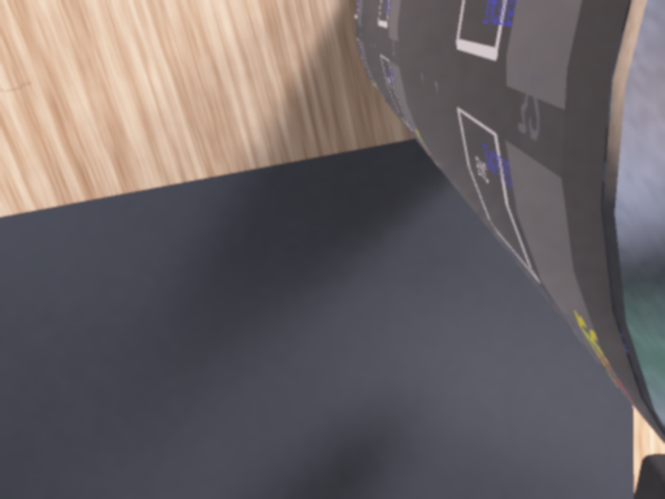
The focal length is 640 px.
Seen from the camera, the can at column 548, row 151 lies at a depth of 29 mm.
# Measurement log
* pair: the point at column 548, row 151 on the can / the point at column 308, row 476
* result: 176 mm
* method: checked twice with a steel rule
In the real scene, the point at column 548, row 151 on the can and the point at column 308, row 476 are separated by 176 mm, point to point.
